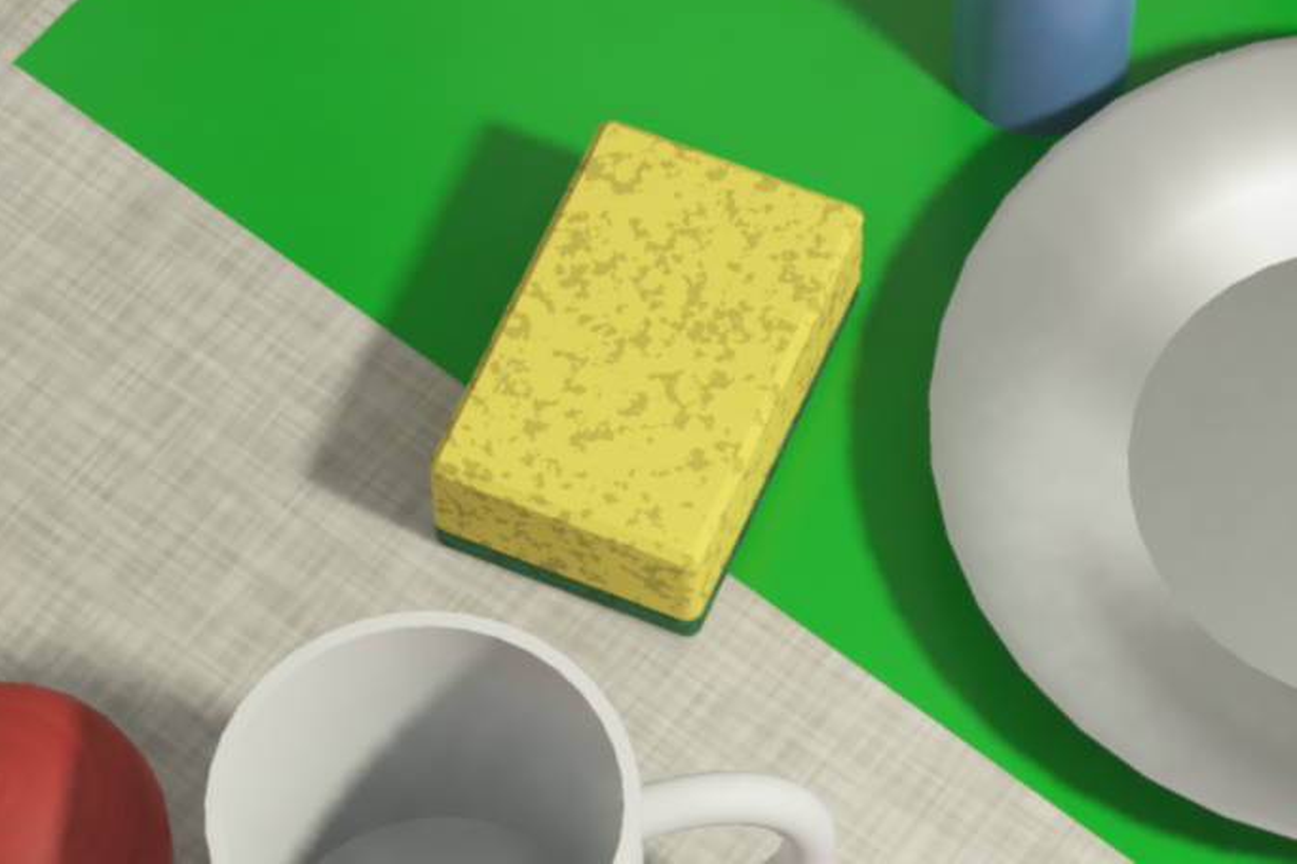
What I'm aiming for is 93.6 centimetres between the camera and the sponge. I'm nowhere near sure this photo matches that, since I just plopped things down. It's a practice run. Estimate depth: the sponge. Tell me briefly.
Roughly 114.9 centimetres.

